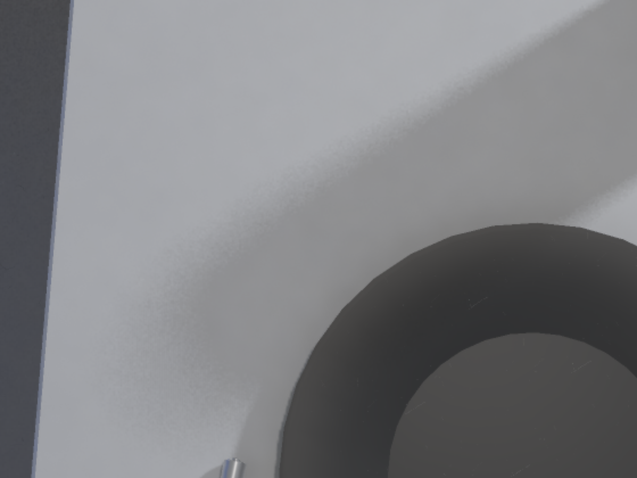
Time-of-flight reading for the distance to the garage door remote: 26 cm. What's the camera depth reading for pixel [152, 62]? 113.7 cm
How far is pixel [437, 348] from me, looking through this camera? 111.2 cm
